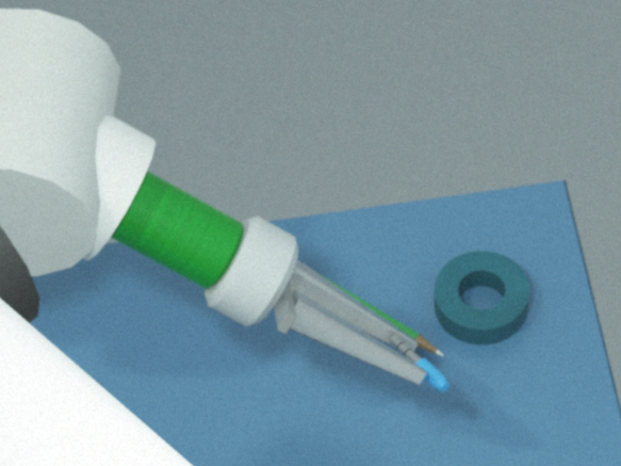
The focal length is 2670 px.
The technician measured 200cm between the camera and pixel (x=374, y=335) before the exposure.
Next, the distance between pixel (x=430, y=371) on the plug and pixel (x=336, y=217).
It comes to 30cm.
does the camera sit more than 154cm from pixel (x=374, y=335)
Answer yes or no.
Yes.
